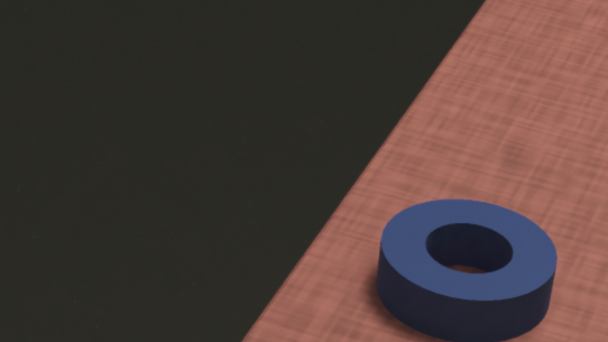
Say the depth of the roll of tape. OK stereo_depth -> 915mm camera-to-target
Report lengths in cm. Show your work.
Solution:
Distance from the camera = 91.5 cm (your figure)
Answer: 91.5 cm
